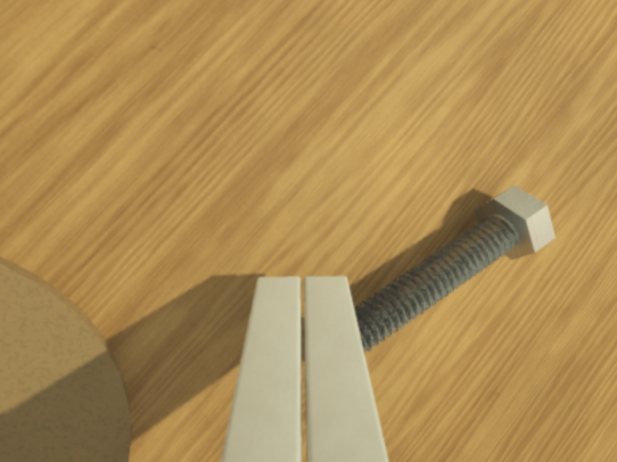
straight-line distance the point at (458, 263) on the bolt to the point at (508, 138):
4.7 cm
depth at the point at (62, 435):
9.2 cm
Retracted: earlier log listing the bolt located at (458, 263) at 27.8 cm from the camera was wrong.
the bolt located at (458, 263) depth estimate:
11.3 cm
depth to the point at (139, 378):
10 cm
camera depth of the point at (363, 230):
11.7 cm
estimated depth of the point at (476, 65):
12.1 cm
